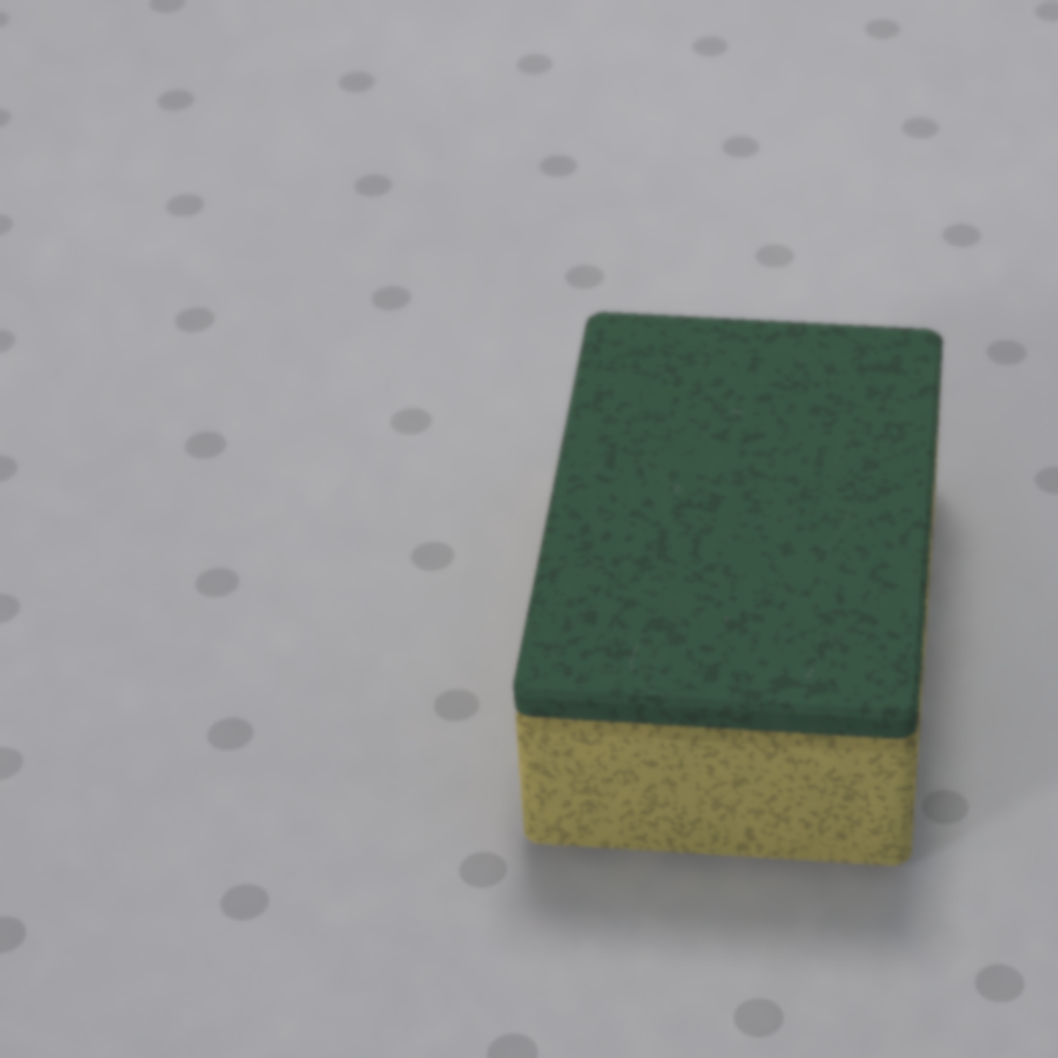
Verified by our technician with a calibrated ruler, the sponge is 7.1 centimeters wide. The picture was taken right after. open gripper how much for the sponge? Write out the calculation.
Physical span ≈ 7.1 cm (from the question)
So the width is 7.1 cm.
